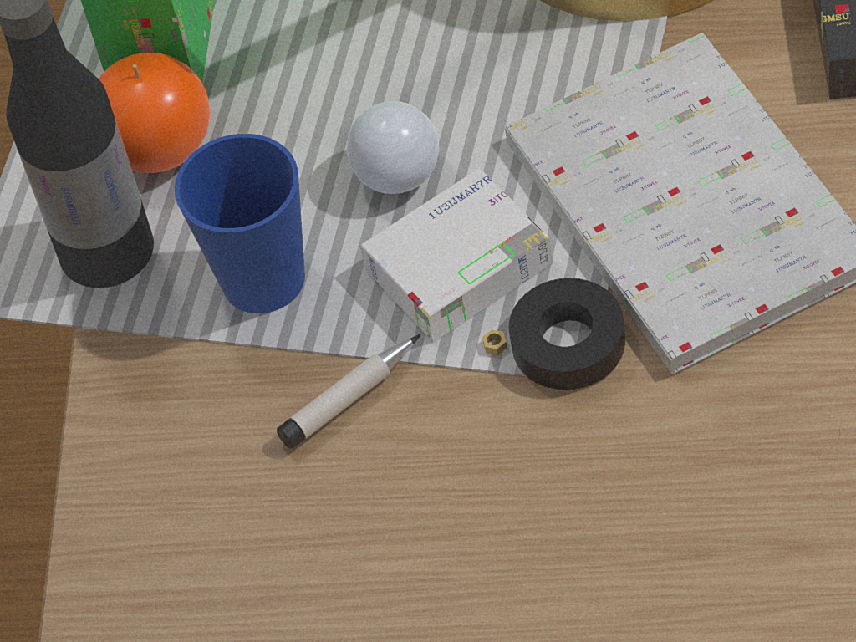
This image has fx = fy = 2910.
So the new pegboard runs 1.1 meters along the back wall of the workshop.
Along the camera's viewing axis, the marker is 1.7 meters out.
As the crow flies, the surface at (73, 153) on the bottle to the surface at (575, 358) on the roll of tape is 0.31 meters.
